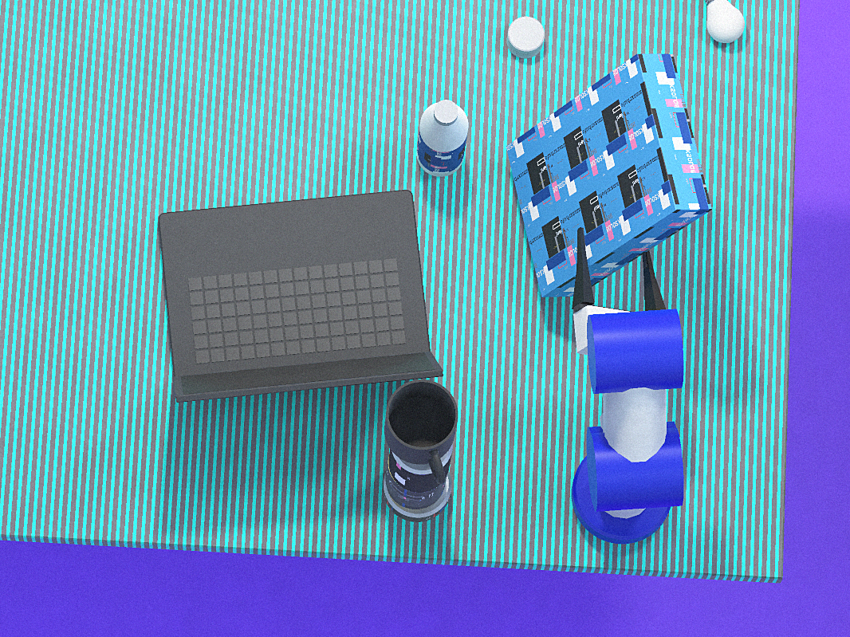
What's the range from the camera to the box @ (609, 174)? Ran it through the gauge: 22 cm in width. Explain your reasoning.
True size ≈ 22.0 cm (given)
Edge pixels: (586, 90), (629, 262)
Size in pixels = √((629 − 586)² + (262 − 90)²) = 177 px
Focal length ≈ 4270 px
Depth = focal length × true size ÷ size in pixels = 4270 × 22.0 ÷ 177 = 530.7 cm
